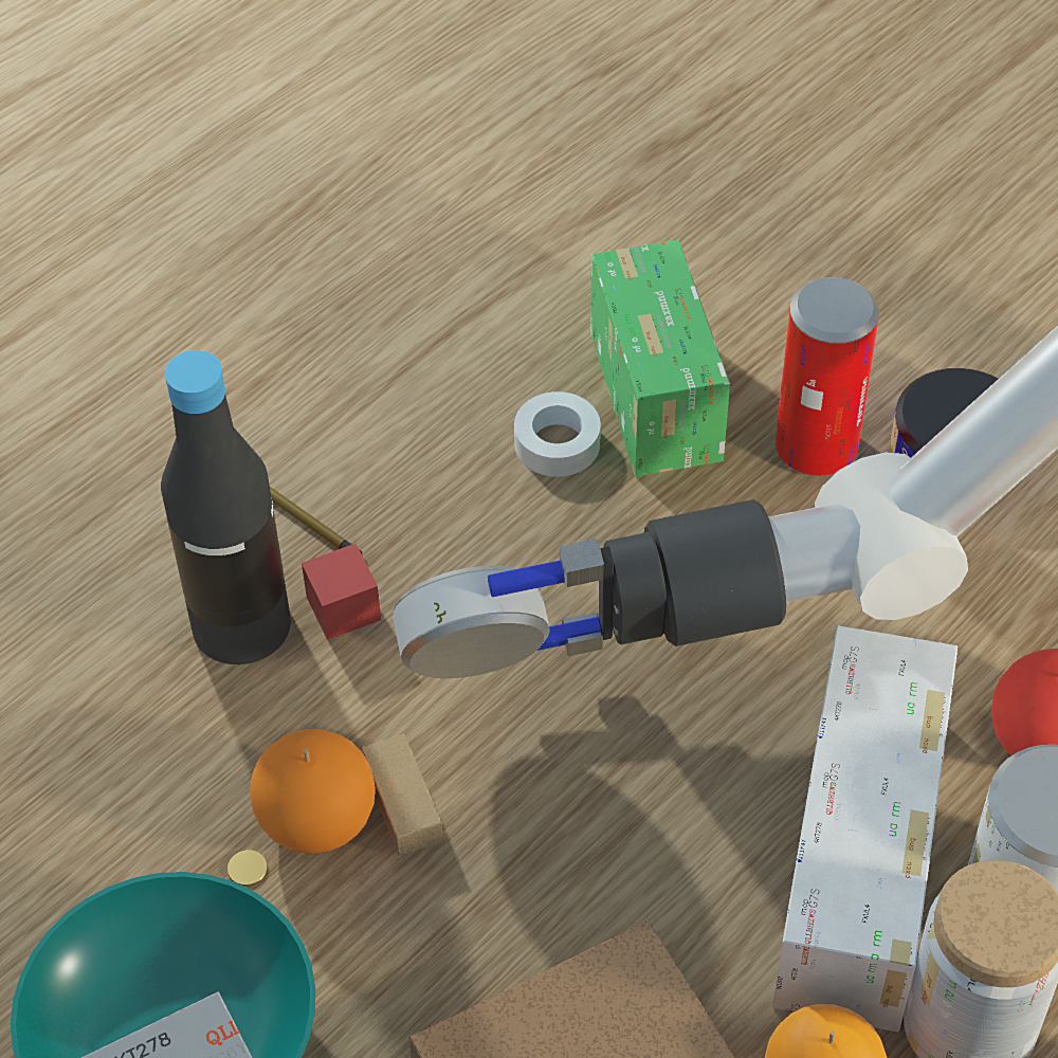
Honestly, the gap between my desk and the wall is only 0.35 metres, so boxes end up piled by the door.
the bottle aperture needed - 0.06 metres
